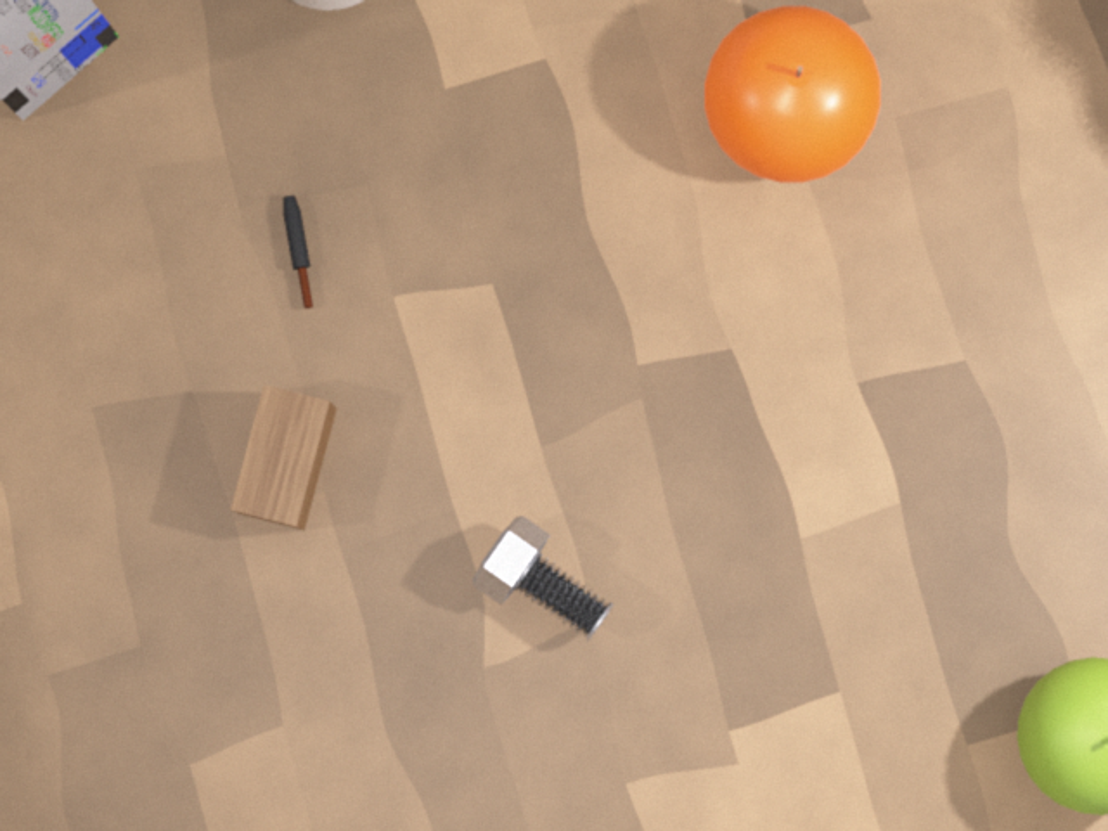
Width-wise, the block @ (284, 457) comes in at 3.1cm.
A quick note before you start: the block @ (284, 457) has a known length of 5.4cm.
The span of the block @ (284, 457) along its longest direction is 5.4cm.
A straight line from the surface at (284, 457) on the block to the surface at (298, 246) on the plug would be 9.4cm long.
